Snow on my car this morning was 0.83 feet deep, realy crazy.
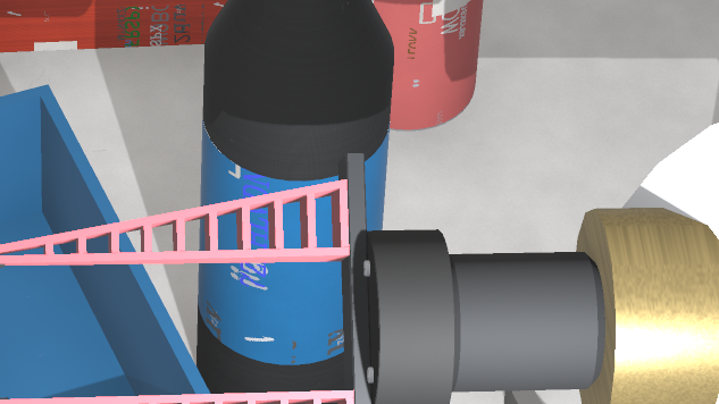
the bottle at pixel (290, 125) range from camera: 5 feet
